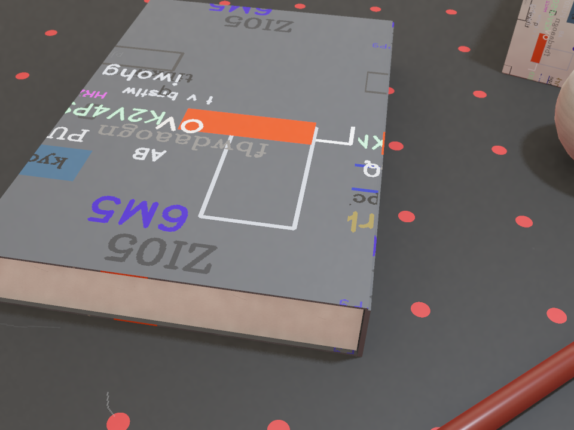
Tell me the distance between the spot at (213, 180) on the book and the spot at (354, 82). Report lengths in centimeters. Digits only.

10.9

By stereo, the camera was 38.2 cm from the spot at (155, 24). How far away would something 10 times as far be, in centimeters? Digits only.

382

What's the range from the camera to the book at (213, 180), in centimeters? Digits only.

27.5

